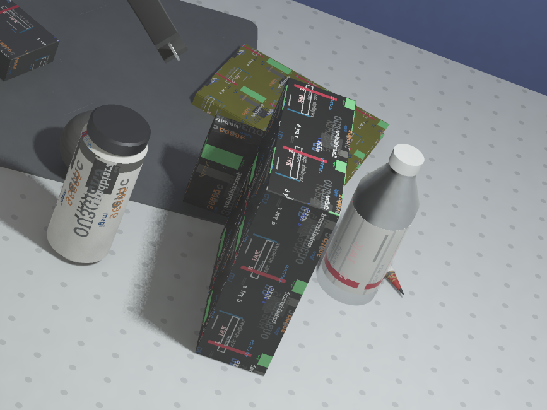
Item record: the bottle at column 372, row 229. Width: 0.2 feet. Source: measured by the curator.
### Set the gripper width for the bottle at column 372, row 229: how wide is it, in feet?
0.2 feet, as you mentioned.

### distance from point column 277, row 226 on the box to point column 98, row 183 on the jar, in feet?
Straight line: 0.6 feet.

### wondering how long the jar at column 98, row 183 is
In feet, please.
0.5 feet end to end.

